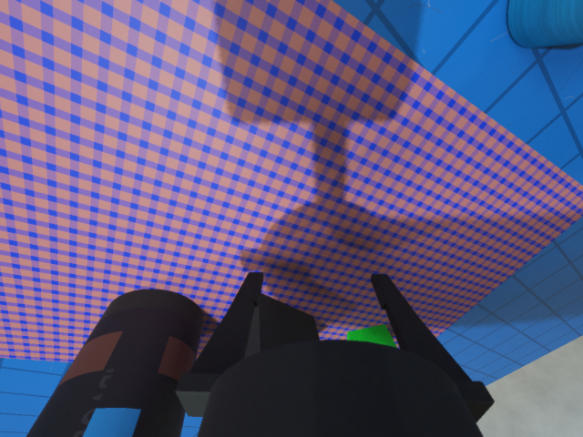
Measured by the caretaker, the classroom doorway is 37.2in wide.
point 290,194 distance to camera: 5.1in
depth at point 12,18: 3.1in
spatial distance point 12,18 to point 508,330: 17.6in
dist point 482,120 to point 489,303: 7.7in
